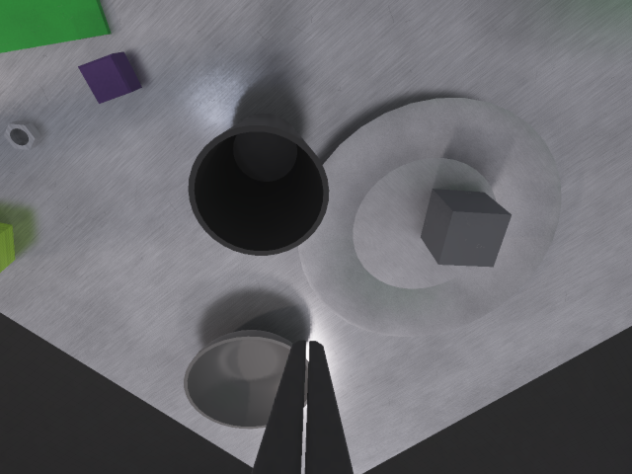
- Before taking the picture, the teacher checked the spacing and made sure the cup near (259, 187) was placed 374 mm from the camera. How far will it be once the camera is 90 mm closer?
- 284 mm
